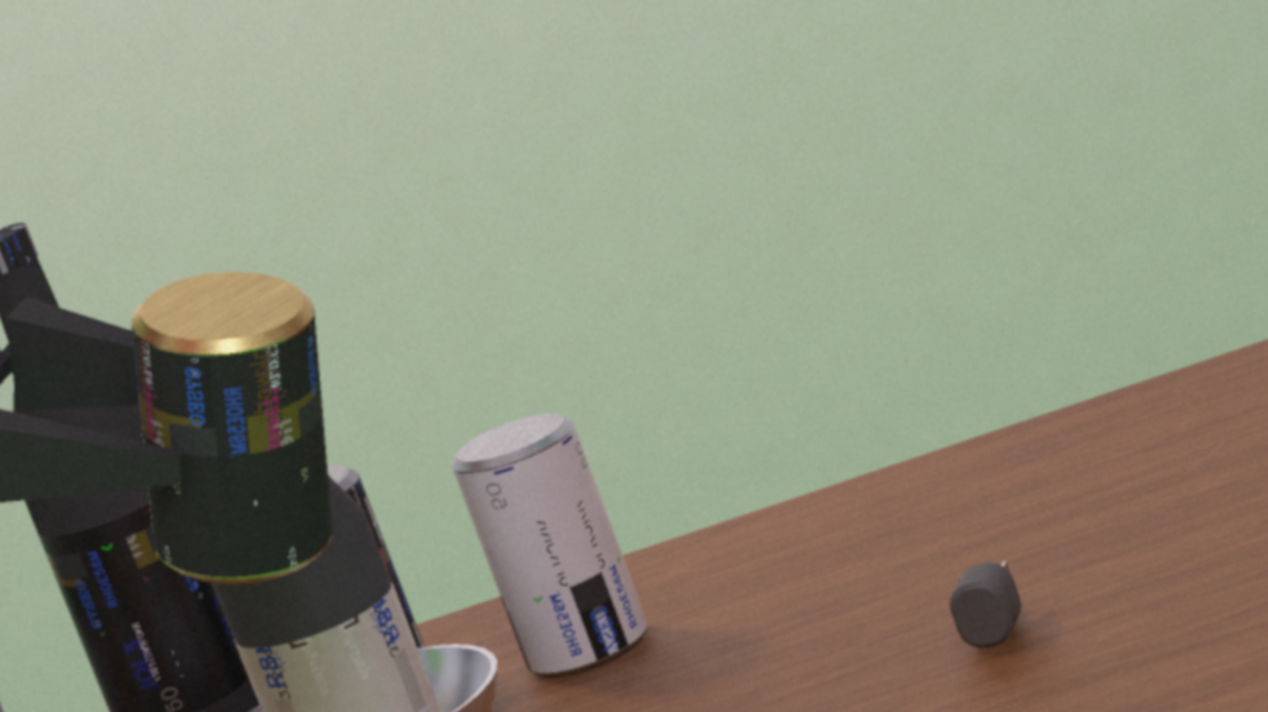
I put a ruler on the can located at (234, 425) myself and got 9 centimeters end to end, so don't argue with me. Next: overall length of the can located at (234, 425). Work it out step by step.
Physical size ≈ 9.0 cm (as stated)
No estimate is needed, so the answer is 9.0 cm.
